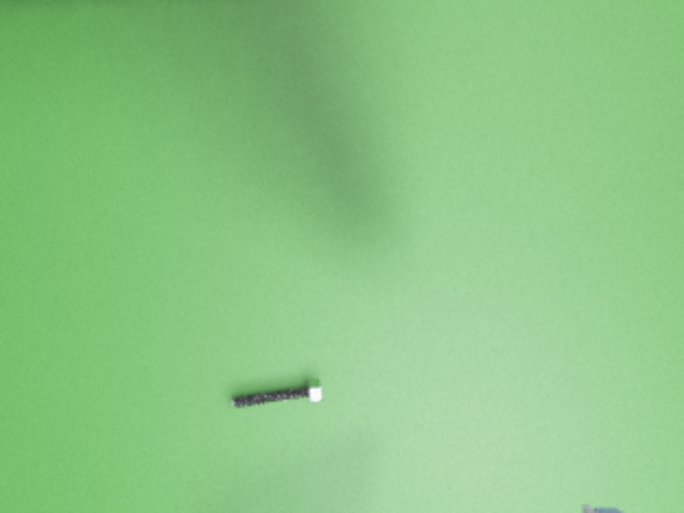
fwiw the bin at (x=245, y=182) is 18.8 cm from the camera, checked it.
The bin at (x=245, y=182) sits 18.8 cm from the camera.
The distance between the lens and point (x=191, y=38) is 18.2 cm.
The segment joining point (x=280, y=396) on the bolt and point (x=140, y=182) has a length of 5.6 cm.
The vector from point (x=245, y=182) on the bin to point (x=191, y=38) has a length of 3.3 cm.
